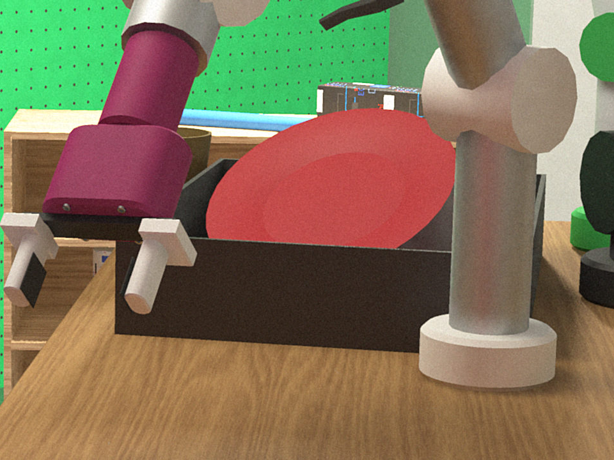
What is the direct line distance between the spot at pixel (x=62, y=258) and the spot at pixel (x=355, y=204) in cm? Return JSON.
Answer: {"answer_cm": 185}
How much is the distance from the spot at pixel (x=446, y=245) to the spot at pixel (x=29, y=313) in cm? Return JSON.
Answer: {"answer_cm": 181}
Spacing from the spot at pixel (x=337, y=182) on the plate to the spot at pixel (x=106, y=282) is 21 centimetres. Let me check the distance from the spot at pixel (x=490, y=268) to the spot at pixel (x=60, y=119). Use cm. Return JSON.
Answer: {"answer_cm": 201}
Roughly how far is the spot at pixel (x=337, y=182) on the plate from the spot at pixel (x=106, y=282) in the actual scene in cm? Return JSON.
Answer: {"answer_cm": 21}
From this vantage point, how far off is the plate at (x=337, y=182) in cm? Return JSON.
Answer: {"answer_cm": 163}
